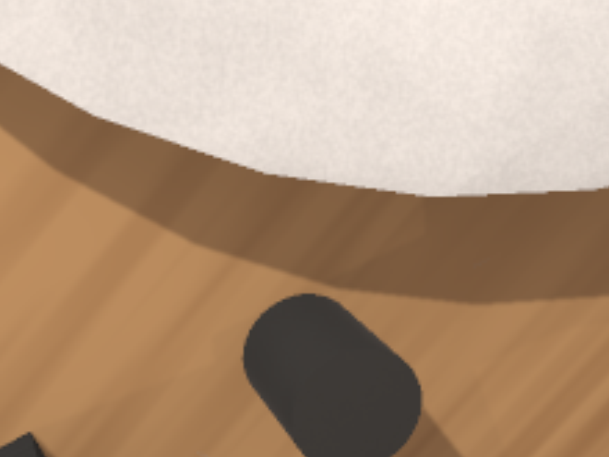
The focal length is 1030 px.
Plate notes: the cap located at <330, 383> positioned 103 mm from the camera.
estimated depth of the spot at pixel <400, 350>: 124 mm
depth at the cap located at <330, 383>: 103 mm
